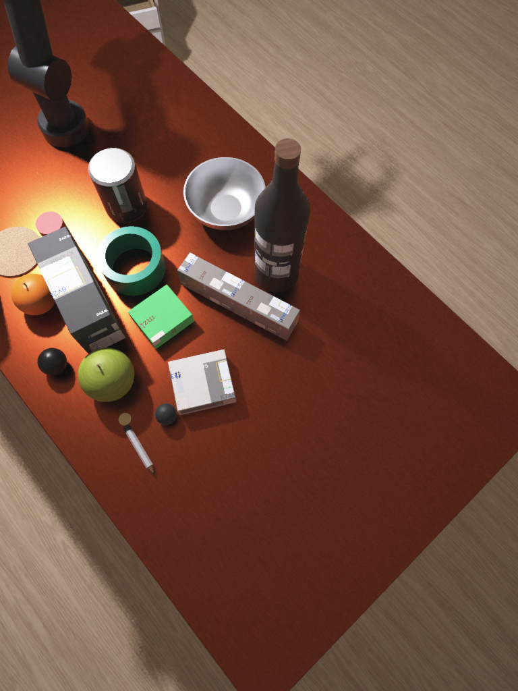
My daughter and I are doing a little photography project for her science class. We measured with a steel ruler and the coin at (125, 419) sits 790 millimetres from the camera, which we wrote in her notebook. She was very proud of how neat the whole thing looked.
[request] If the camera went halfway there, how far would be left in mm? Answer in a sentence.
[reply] That comes to 395 millimetres.
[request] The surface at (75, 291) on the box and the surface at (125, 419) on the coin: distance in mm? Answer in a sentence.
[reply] Measured point to point, the surface at (75, 291) on the box and the surface at (125, 419) on the coin are 206 millimetres apart.
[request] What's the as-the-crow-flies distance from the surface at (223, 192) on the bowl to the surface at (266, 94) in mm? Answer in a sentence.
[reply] A straight line from the surface at (223, 192) on the bowl to the surface at (266, 94) would be 1313 millimetres long.
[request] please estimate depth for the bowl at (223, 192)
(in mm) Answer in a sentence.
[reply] The camera sees the bowl at (223, 192) at a depth of 930 millimetres.
